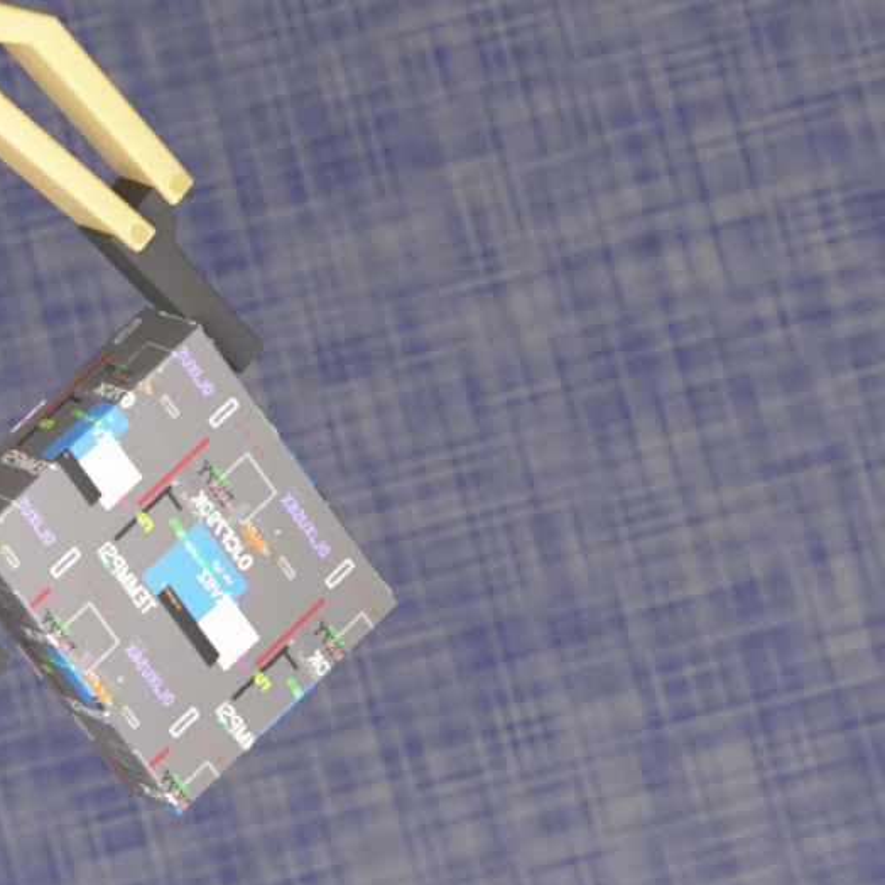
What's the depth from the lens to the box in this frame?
1.68 metres
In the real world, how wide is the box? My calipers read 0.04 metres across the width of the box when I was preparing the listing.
0.04 metres
